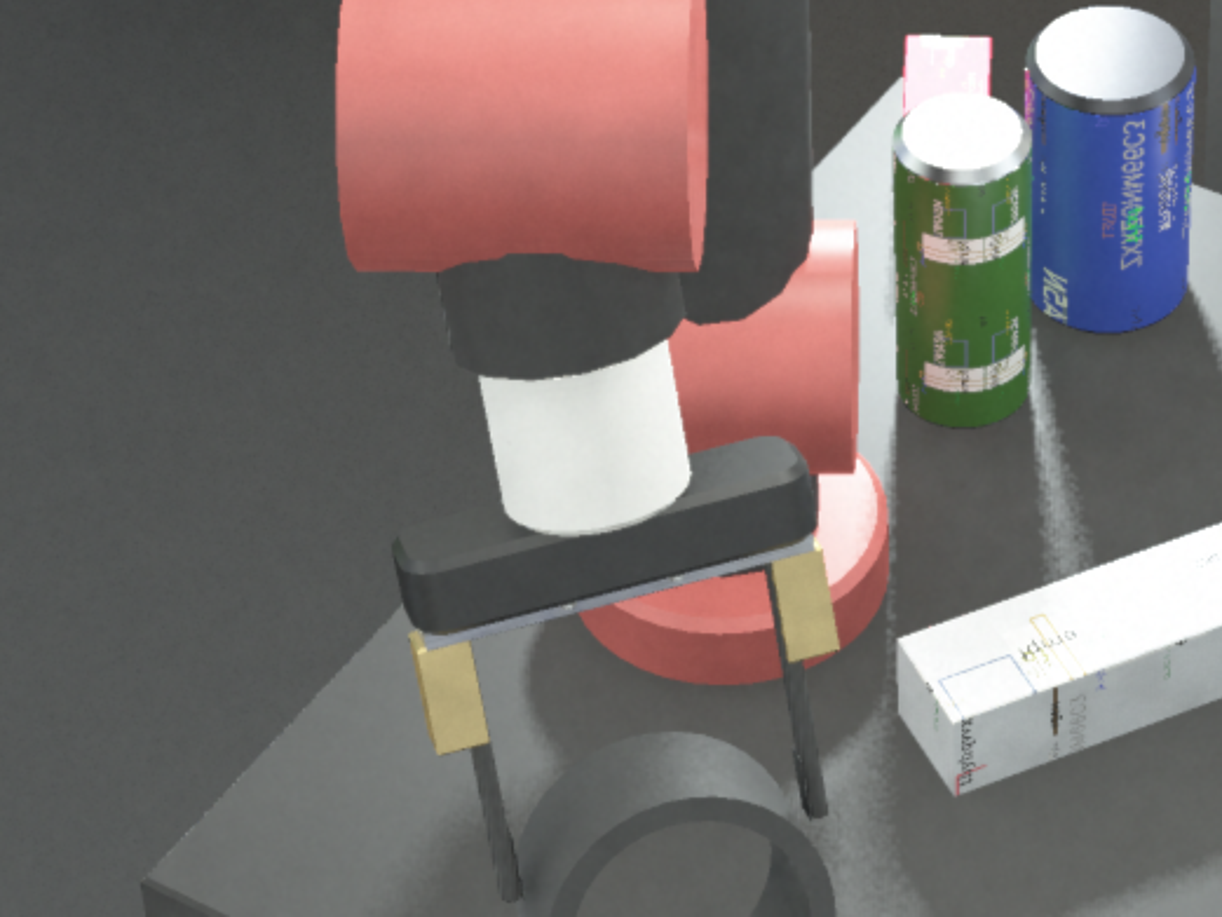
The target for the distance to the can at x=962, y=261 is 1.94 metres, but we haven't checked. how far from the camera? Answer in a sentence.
The depth of the can at x=962, y=261 is 1.88 metres.
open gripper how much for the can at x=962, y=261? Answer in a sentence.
The span of the can at x=962, y=261 from edge to edge is 0.05 metres.
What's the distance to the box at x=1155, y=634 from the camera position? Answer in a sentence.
The depth of the box at x=1155, y=634 is 1.8 metres.
